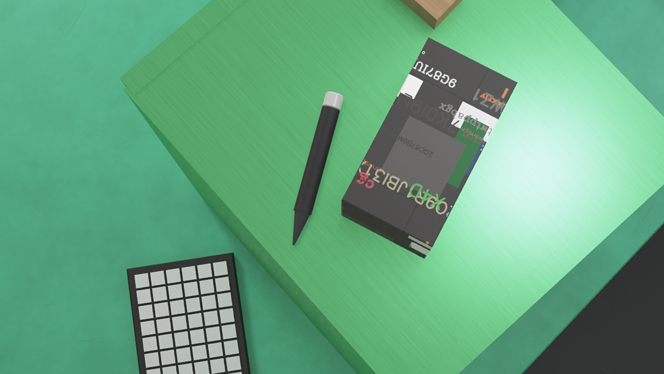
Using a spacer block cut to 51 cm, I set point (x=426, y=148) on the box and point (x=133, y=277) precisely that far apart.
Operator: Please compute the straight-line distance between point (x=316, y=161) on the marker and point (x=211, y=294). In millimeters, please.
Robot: 423 mm
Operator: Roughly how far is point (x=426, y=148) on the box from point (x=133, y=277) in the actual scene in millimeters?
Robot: 510 mm
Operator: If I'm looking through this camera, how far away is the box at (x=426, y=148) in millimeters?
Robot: 598 mm
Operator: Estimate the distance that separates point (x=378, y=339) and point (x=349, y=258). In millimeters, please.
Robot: 47 mm
